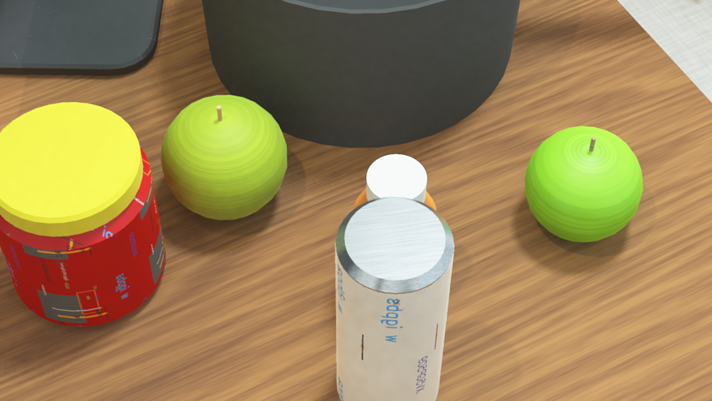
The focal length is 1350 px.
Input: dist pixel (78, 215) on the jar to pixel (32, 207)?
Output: 2.3 cm
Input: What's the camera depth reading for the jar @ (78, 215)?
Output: It's roughly 65.4 cm from the lens.
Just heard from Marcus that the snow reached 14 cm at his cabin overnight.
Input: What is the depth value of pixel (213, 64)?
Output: Around 84.3 cm.
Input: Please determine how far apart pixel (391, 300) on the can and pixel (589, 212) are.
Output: They're about 17.5 cm apart.
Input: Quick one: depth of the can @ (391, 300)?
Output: 59.2 cm.
